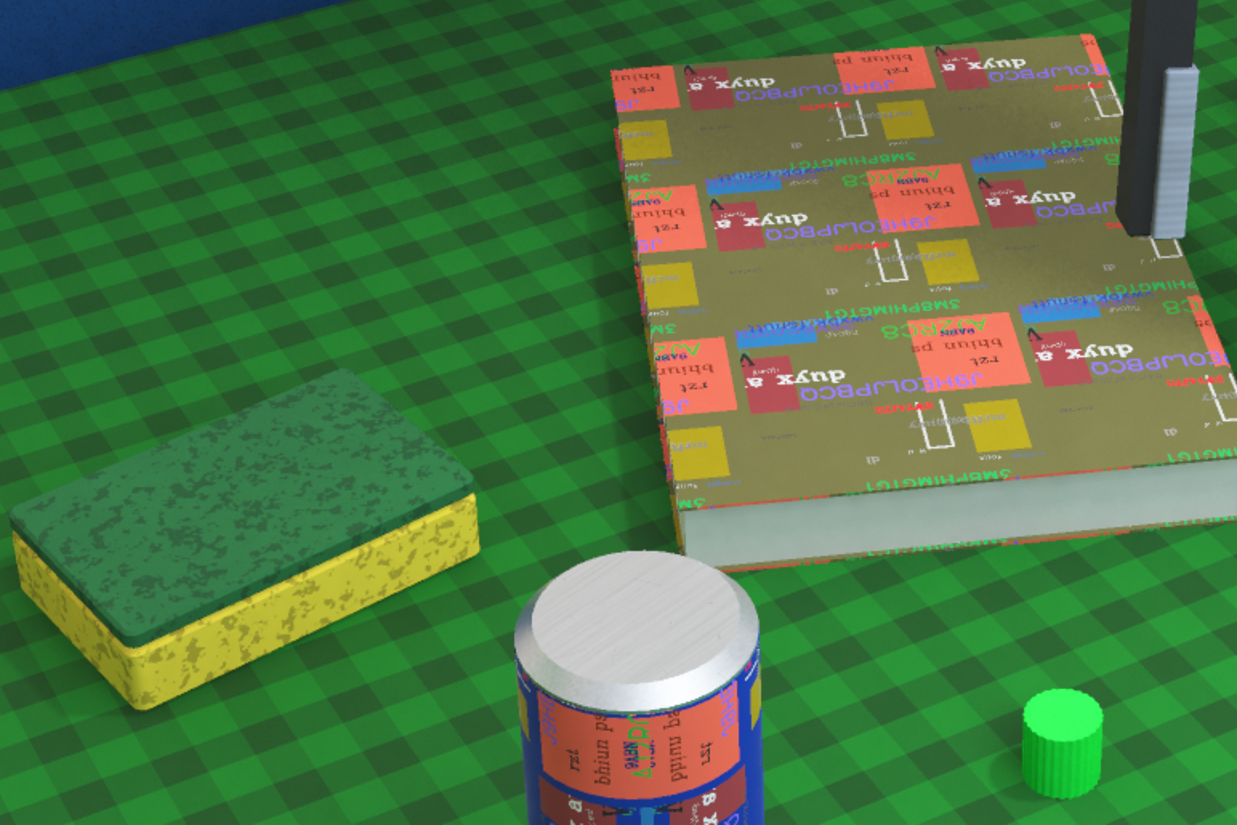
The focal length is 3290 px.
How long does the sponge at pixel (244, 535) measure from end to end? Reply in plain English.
11.5 cm.
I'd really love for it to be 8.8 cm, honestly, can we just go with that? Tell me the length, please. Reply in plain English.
It measures roughly 11.5 cm.
